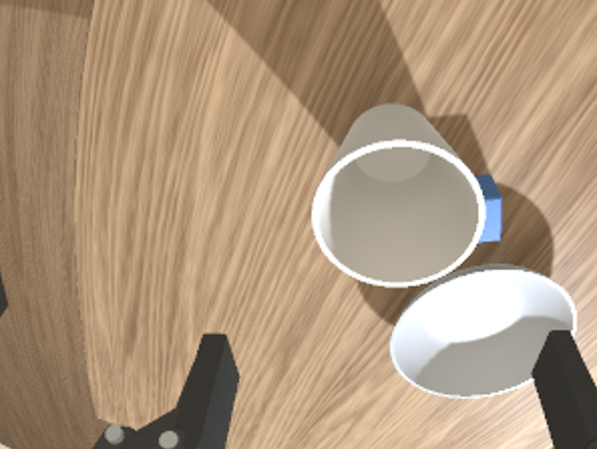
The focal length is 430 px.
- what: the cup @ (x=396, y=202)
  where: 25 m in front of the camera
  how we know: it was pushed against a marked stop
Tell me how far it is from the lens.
I think there's been a mix-up: it looks like 25.2 centimetres, not 25 m.
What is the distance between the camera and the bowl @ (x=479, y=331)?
33 centimetres or so.
